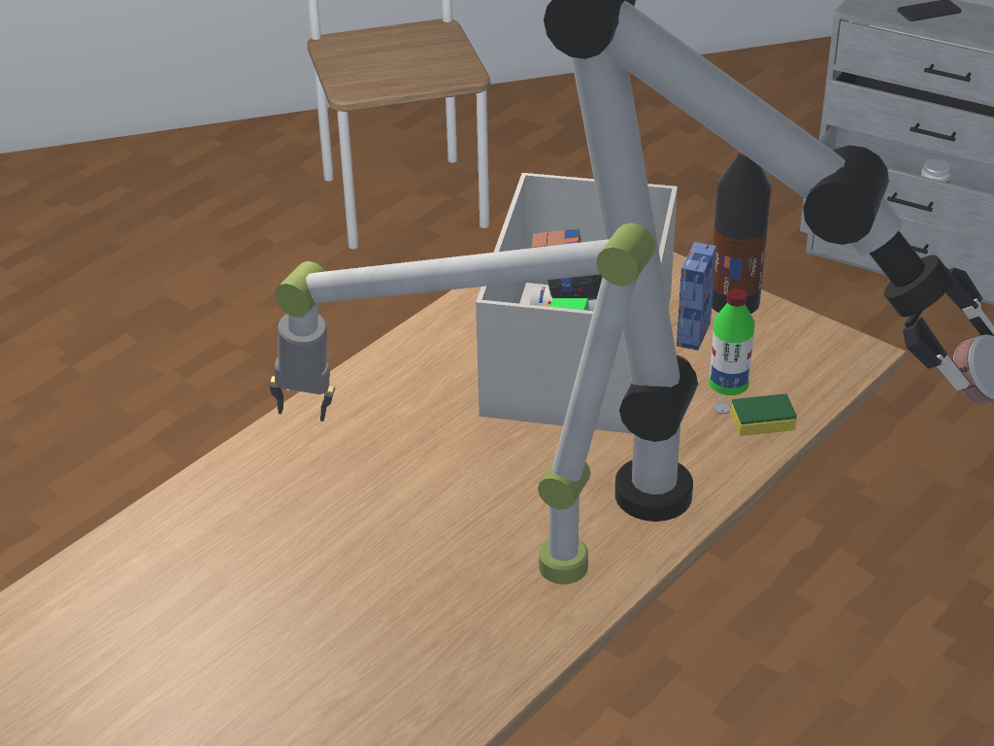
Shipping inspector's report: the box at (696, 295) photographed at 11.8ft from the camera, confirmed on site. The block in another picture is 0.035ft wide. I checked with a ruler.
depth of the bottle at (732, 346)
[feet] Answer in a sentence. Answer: That's 11.4ft.
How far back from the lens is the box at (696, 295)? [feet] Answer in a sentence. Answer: It's 11.8ft, as stated.
